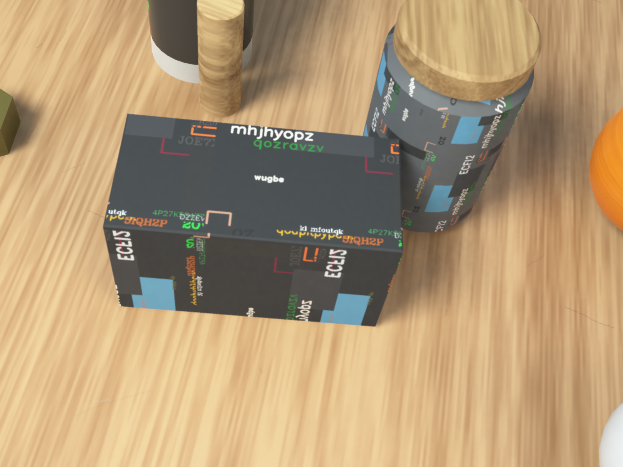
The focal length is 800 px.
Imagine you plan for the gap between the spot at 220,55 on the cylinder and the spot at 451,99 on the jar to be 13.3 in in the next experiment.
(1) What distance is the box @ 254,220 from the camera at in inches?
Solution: 13 in.
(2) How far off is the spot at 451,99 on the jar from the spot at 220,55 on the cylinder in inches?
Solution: 5.2 in.
